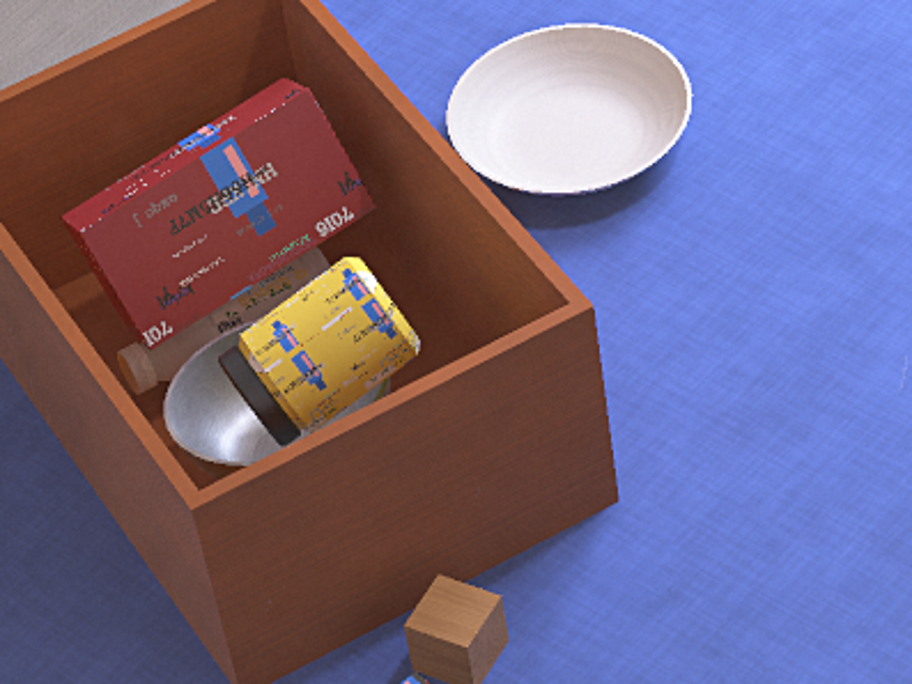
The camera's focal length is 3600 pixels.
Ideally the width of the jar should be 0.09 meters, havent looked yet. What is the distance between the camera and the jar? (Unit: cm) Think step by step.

Real span ≈ 7.0 cm
Endpoints: (282, 303), (355, 401)
Span in the image = √((355 - 282)² + (401 - 303)²) = 122 px
Distance = focal length × real span / span in the image = 3600 × 7.0 / 122 = 206.6 cm
